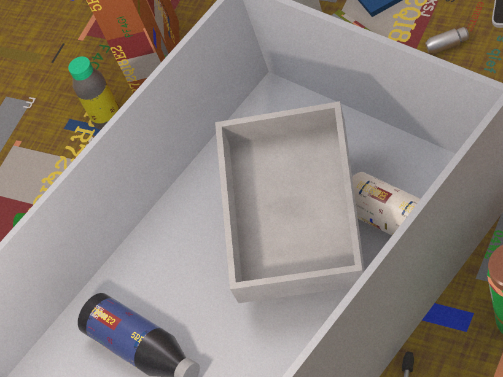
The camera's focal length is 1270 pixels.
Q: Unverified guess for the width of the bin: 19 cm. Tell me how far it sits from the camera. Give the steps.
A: Physical size ≈ 15.2 cm
Edges: (223, 211), (354, 193)
Size in pixels = √((354 - 223)² + (211 - 193)²) = 132 px
Distance = focal length · physical size / size in pixels = 1270 · 15.2 / 132 = 146.2 cm
